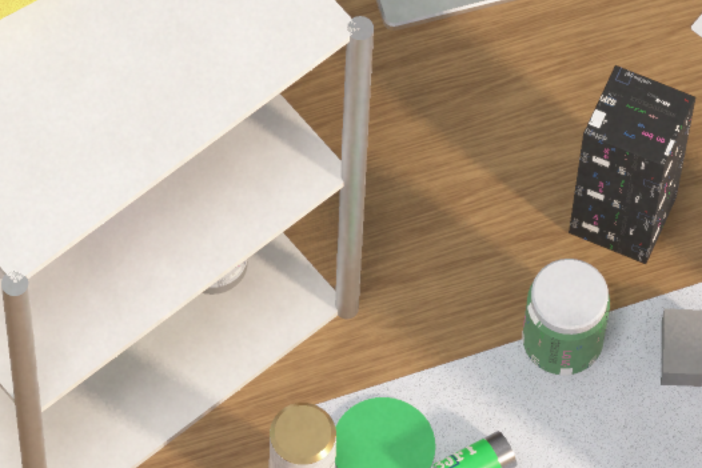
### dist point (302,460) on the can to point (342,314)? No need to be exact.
0.2m

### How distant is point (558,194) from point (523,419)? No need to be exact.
0.2m

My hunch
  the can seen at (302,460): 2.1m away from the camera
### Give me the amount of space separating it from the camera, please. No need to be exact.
4m

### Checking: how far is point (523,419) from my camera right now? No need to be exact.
4.1m

